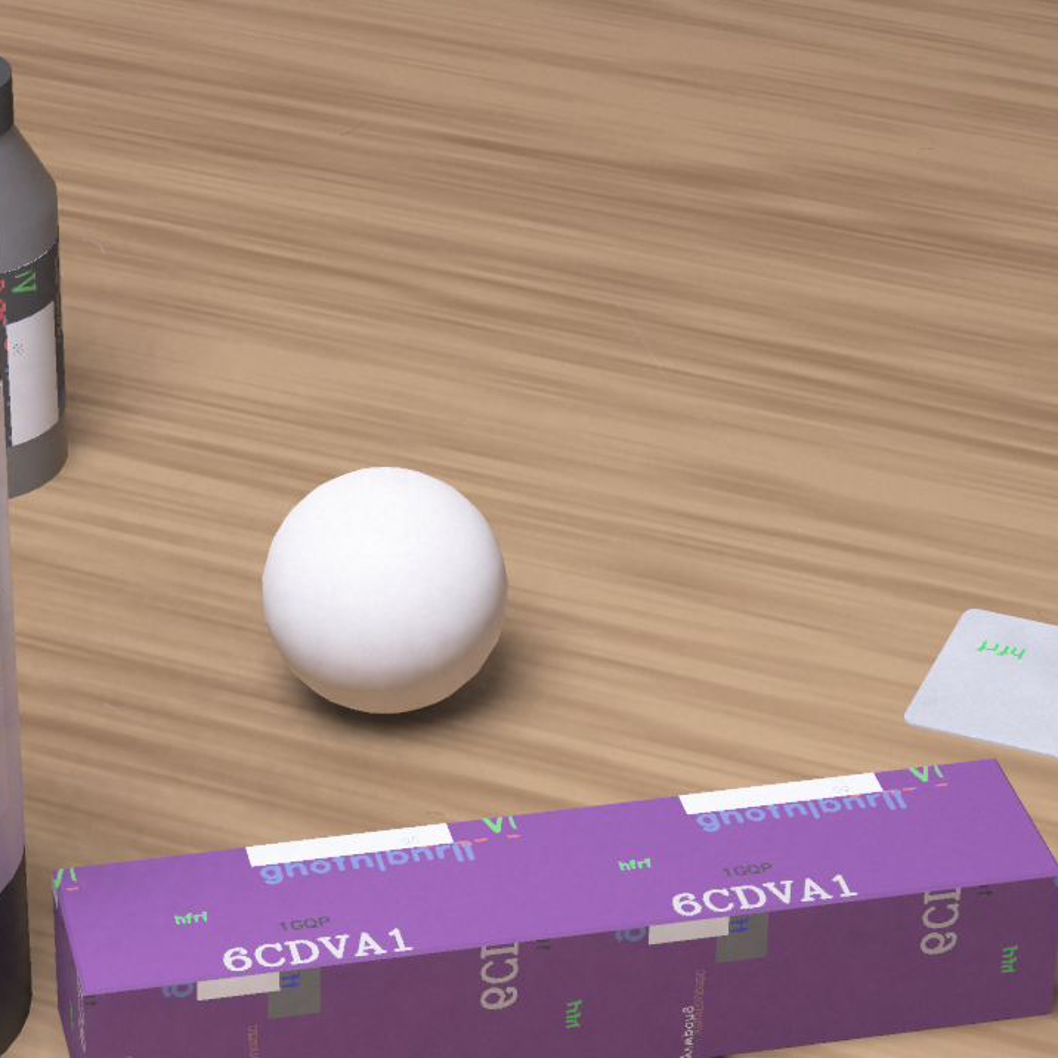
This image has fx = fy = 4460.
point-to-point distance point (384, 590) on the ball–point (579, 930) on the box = 5 in
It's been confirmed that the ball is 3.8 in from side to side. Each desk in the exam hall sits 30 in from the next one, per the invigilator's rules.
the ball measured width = 3.8 in
